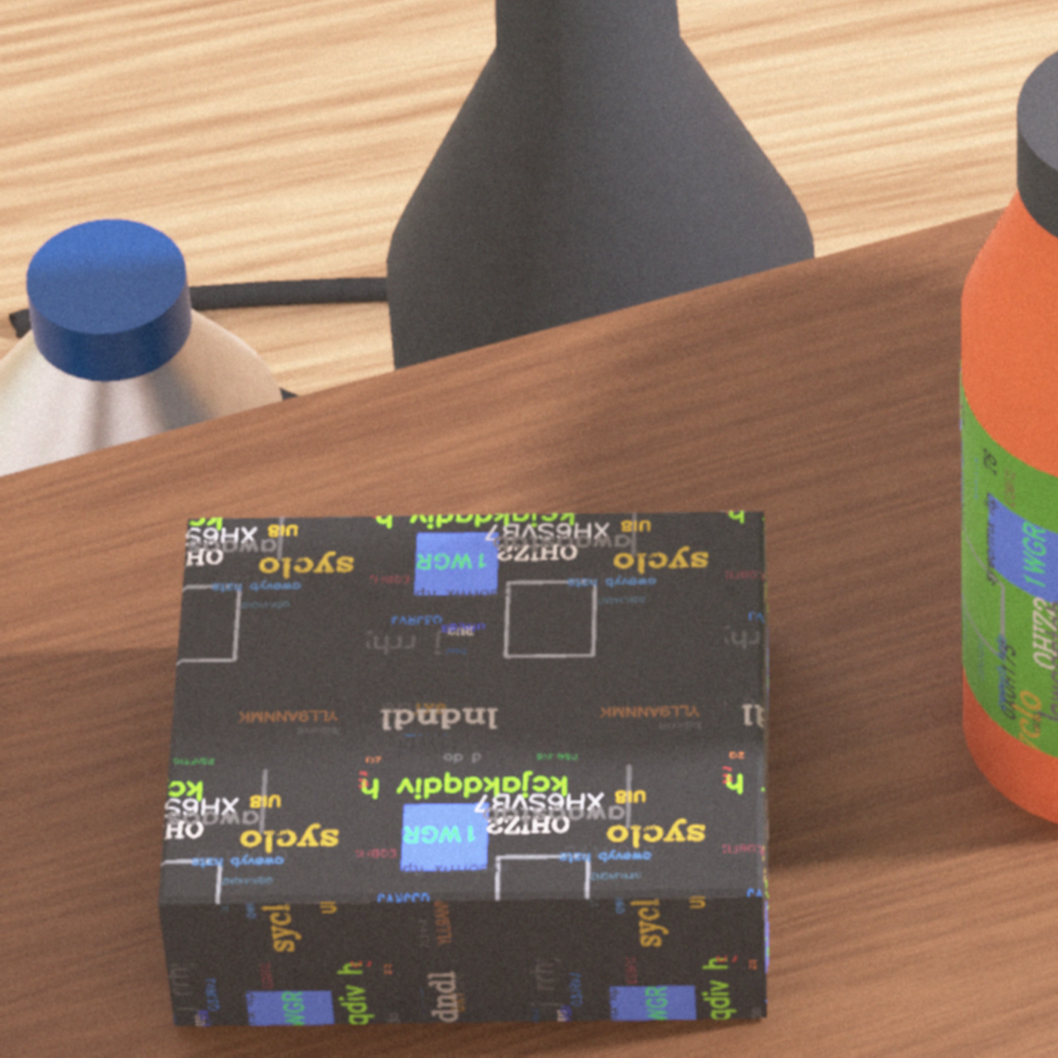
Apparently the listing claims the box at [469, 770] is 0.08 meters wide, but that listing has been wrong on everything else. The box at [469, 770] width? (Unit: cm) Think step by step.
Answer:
Depth ≈ 101.5 cm
Edges: (168, 772), (767, 764)
Size in the image = √((767 - 168)² + (772 - 764)²) = 599 px
Focal length ≈ 7090 px
Real size = depth × size in the image / focal length = 101.5 × 599 / 7090 = 8.6 cm
